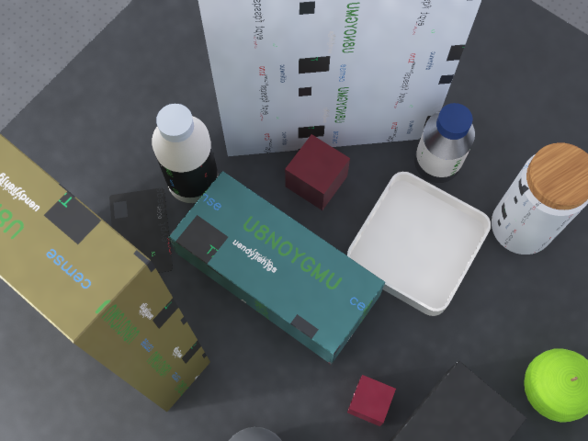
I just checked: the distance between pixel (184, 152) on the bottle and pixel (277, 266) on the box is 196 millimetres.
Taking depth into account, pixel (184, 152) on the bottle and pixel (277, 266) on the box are 196 millimetres apart.
